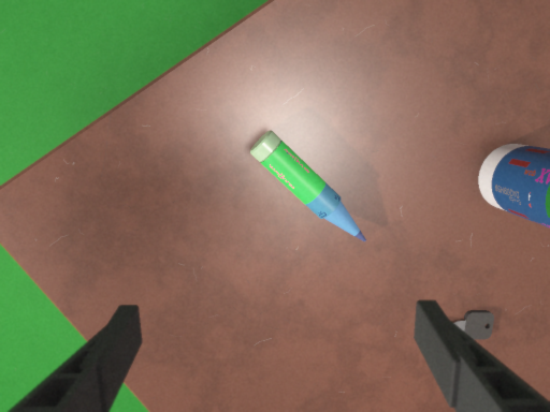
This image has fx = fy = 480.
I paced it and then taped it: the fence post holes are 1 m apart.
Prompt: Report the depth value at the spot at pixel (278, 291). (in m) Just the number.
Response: 0.308

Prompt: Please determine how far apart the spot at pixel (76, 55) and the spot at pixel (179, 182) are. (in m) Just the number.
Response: 0.736

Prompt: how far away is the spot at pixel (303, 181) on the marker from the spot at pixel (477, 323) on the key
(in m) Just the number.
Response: 0.16

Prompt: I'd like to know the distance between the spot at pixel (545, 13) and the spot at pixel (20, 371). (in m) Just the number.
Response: 1.11

